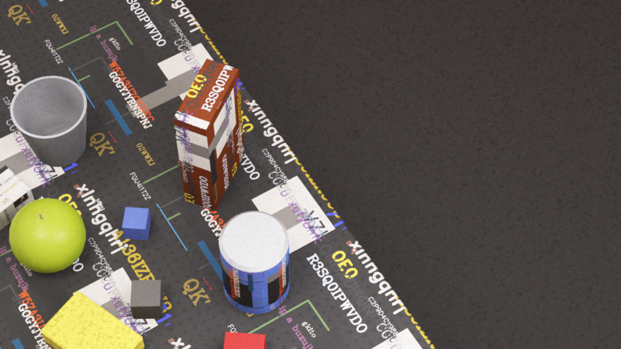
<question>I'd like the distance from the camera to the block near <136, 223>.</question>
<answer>~1.43m.</answer>
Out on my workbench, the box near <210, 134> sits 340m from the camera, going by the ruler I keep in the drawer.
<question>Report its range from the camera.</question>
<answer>I think there's been a mix-up: it looks like 1.35m, not 340m.</answer>
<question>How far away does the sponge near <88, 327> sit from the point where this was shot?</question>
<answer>~1.36m.</answer>
